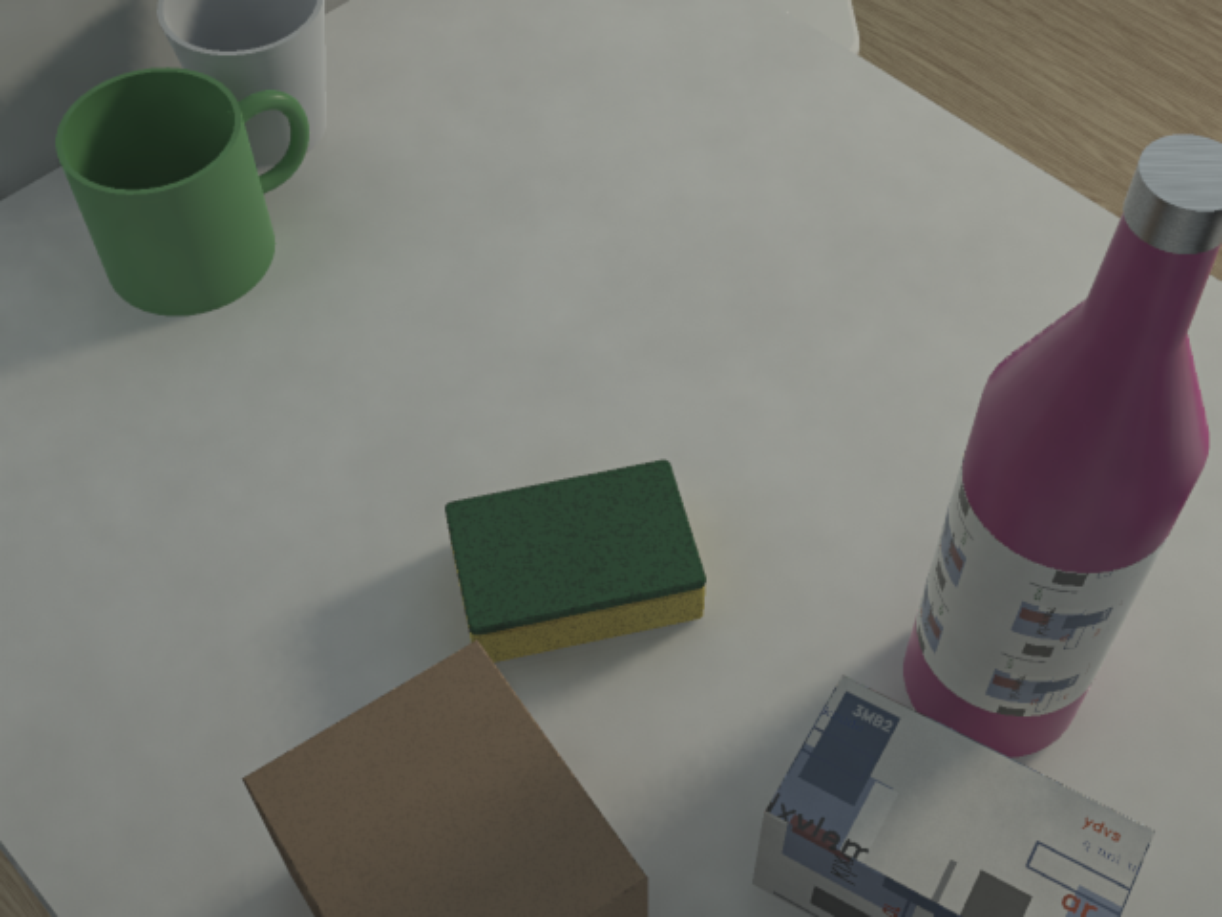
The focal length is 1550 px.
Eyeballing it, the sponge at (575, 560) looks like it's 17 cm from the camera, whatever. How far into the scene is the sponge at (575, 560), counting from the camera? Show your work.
True size: about 7.3 cm
Endpoints: (562, 481), (594, 640)
Size in the image = sqrt((594 - 562)^2 + (640 - 481)^2) = 162 px
Depth = focal length * true size / size in the image = 1550 * 7.3 / 162 = 69.8 cm
